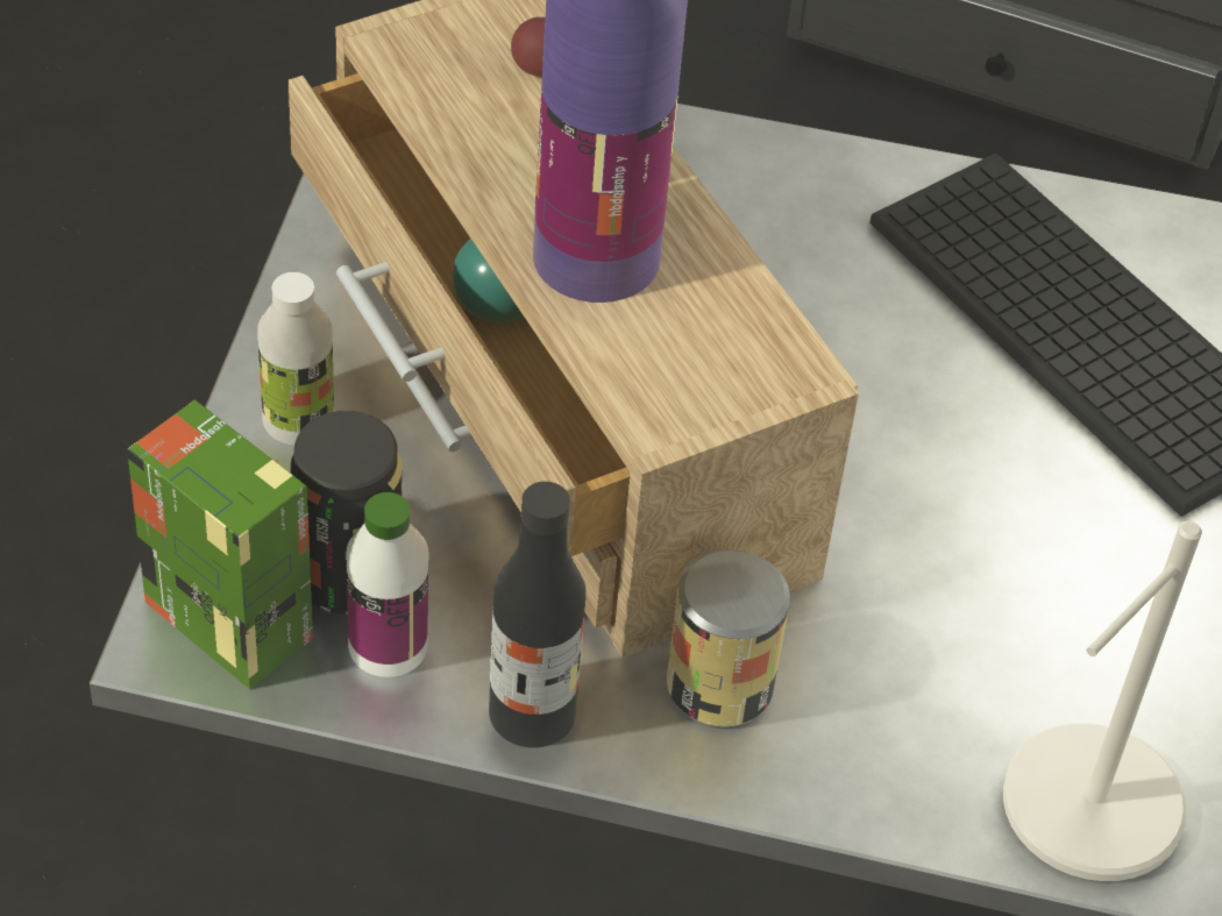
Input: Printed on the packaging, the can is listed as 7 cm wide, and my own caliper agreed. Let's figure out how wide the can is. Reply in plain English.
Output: The answer is 7 cm.
